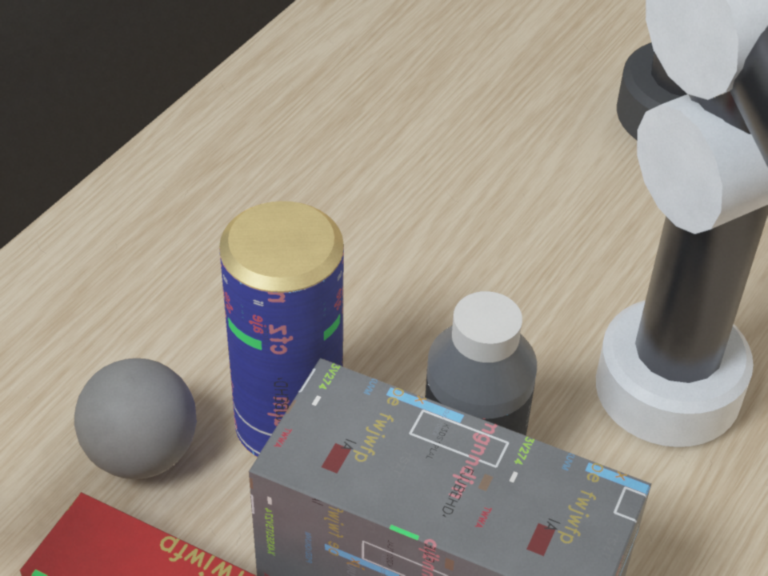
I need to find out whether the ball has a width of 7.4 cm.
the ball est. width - 5.5 cm
